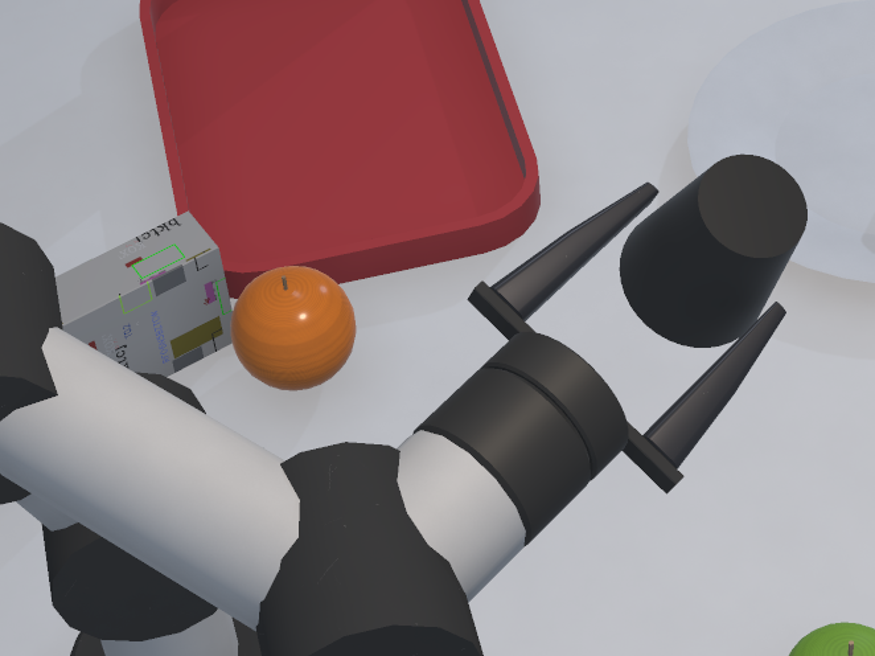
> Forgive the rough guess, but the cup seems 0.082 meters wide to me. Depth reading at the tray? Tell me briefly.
The tray sits 1.575 meters from the camera.
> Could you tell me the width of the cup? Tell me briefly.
The true width of the cup is 0.065 meters.
